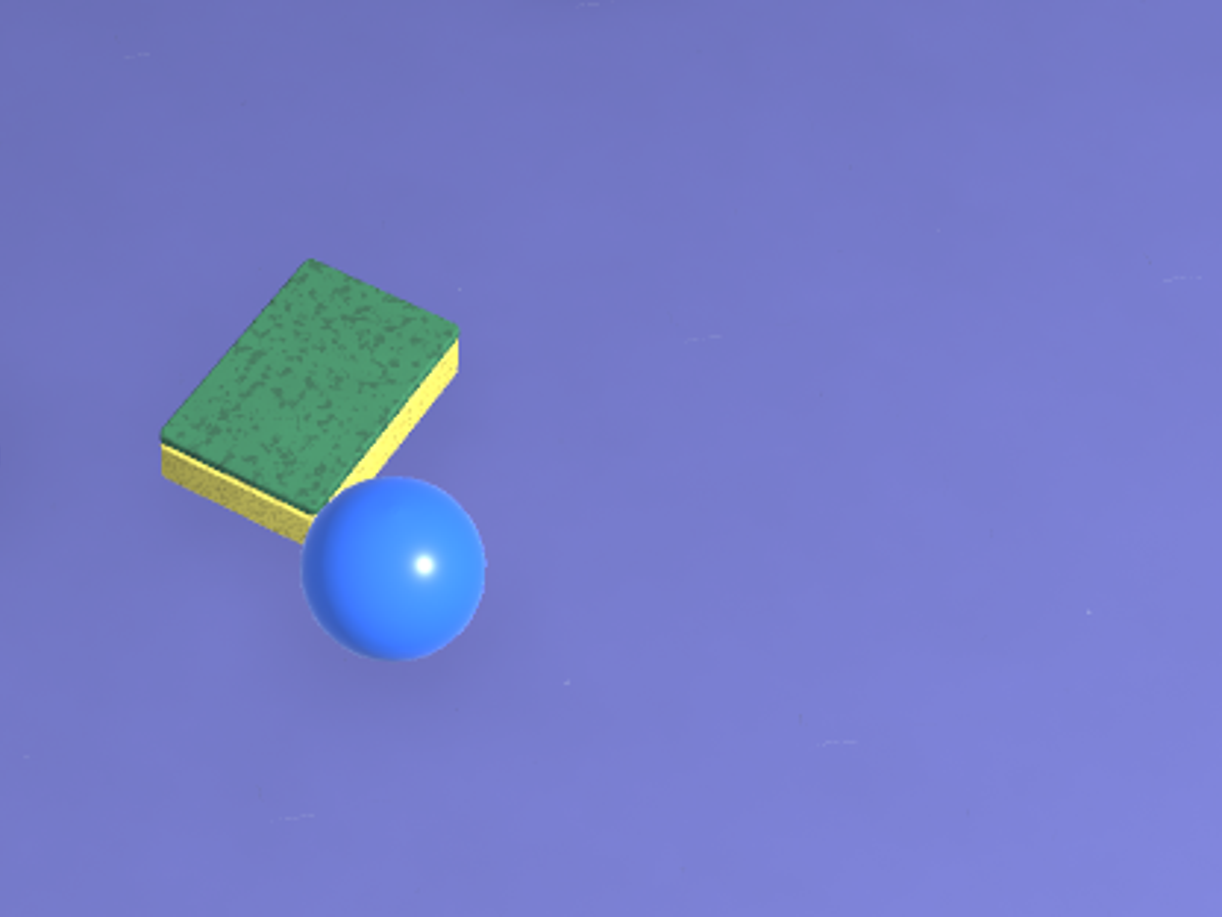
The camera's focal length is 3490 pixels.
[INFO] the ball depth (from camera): 122 centimetres.
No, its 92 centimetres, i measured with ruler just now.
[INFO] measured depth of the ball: 92 centimetres.
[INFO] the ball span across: 5 centimetres.
